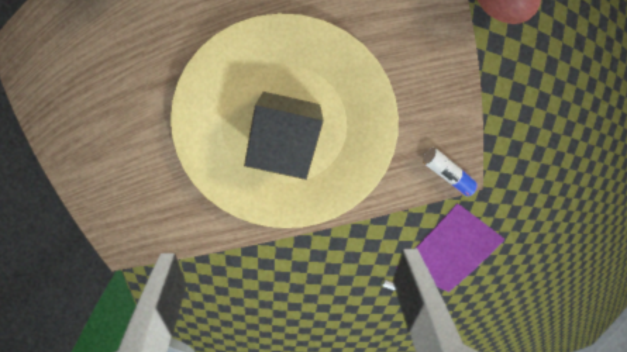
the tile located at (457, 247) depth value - 13.1 in
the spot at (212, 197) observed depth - 10.7 in
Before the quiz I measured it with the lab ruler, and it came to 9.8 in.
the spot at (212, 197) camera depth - 9.8 in
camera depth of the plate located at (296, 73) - 8.5 in
